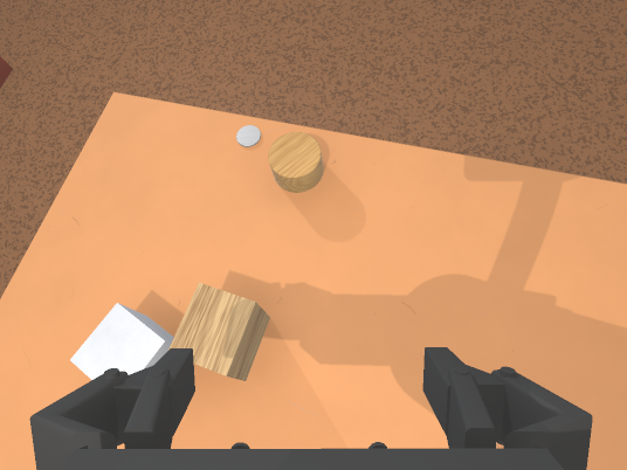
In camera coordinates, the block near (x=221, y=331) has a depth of 255 mm.
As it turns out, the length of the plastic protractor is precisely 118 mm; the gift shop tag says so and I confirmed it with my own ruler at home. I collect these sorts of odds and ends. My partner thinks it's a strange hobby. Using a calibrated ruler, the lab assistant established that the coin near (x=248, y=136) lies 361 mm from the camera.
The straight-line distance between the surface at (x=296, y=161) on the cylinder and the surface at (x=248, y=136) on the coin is 65 mm.
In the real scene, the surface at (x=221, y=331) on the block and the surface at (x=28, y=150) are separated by 1622 mm, point to point.
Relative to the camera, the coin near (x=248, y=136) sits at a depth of 361 mm.
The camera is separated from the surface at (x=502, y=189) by 323 mm.
